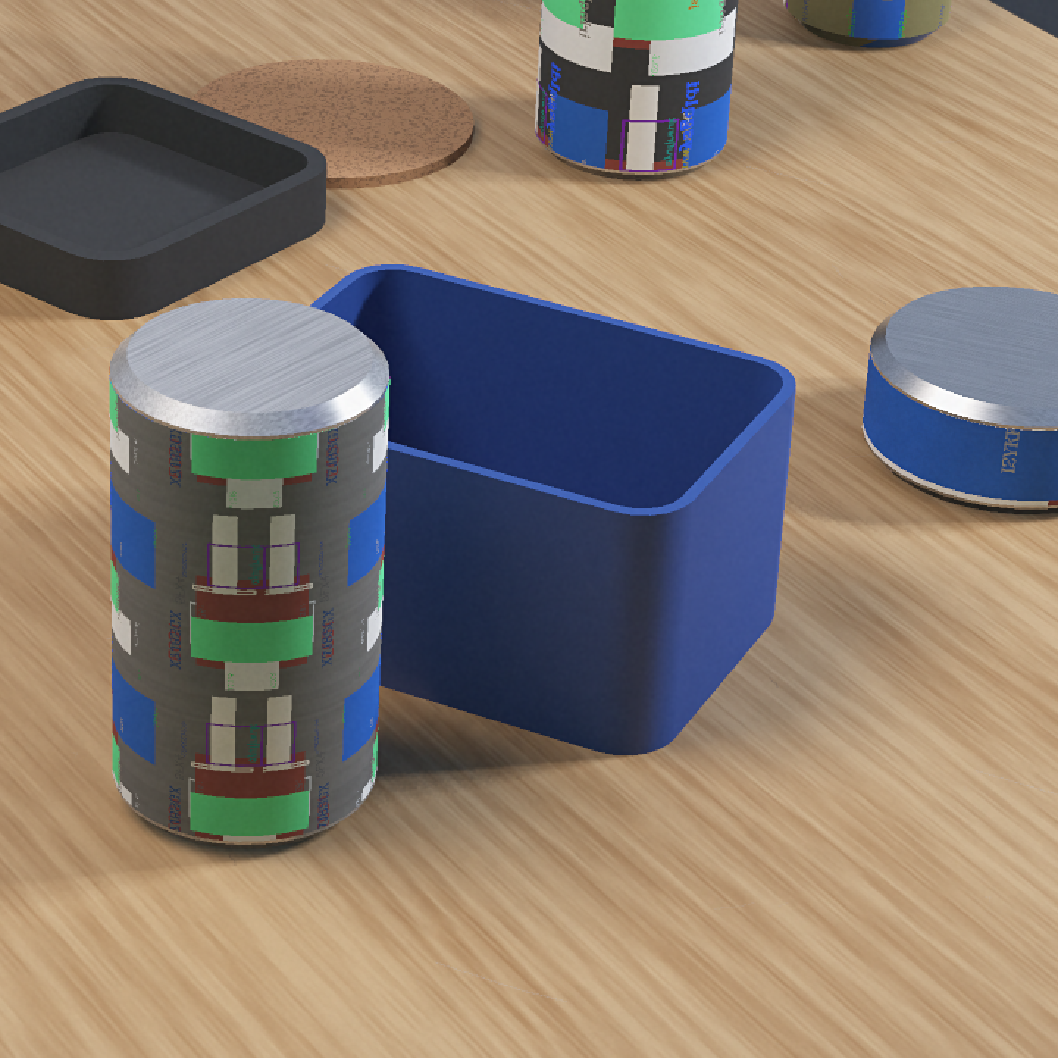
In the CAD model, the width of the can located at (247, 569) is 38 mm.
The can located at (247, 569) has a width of 38 mm.
